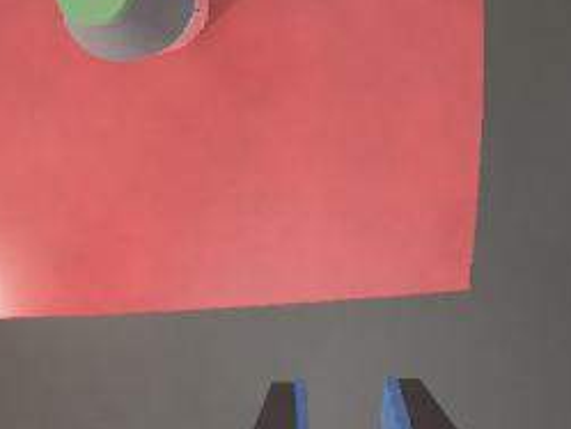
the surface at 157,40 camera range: 247 millimeters
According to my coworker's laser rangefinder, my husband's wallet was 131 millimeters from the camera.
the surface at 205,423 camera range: 1436 millimeters
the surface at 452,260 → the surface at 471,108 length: 130 millimeters
